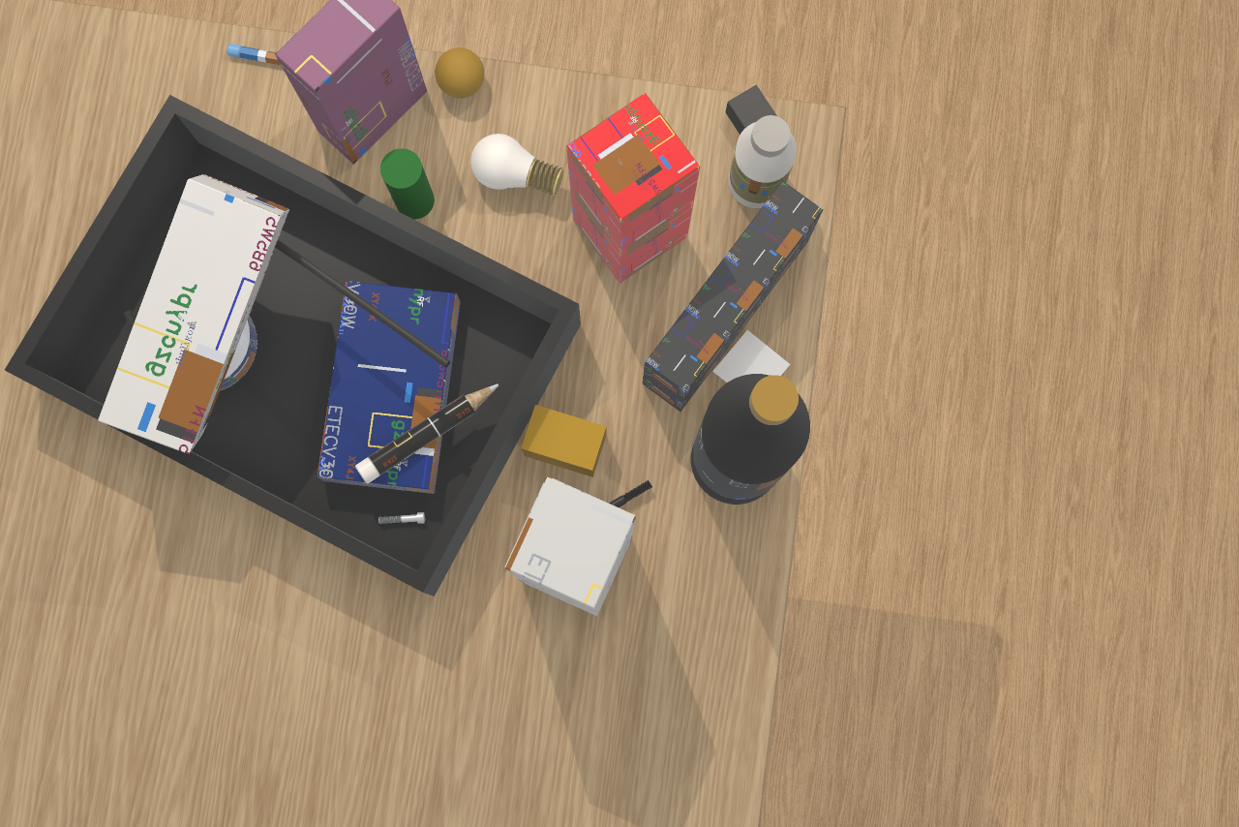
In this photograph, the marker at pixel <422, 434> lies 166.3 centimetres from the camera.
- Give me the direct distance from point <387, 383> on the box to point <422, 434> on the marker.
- It comes to 7.8 centimetres.
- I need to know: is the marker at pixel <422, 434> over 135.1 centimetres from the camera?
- Yes
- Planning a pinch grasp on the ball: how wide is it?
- 5.9 centimetres wide.
